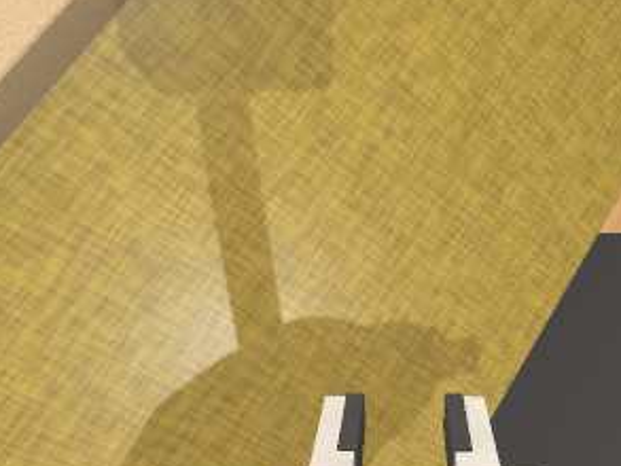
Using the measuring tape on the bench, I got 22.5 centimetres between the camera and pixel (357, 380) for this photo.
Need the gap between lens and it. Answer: 22.5 centimetres.
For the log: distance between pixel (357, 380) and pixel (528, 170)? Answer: 15.2 centimetres.
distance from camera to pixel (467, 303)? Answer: 23.4 centimetres.
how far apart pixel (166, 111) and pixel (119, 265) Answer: 7 centimetres.
